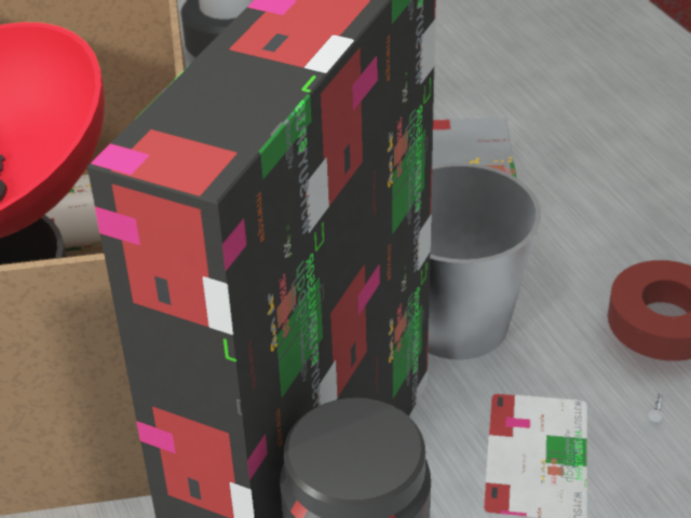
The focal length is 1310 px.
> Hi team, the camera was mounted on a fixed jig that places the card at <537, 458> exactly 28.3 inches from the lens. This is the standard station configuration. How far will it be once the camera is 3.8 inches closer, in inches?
That would be 24.5 inches.
